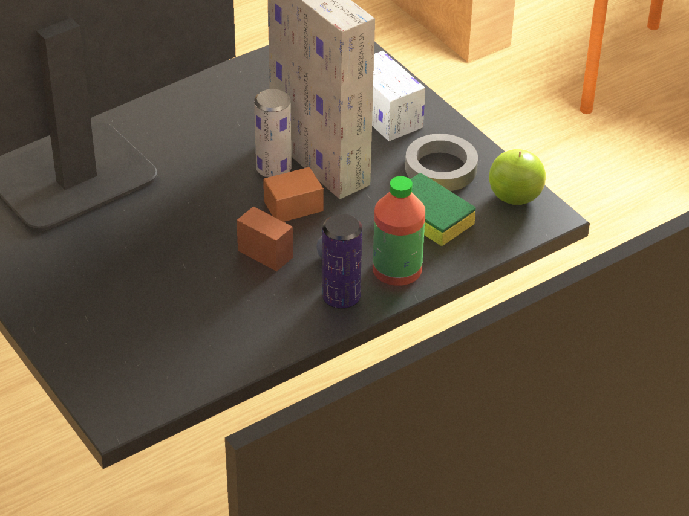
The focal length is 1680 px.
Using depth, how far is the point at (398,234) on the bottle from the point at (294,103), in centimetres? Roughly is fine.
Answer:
31
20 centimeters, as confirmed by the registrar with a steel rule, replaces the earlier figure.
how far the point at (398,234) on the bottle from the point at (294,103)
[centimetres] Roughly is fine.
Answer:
20
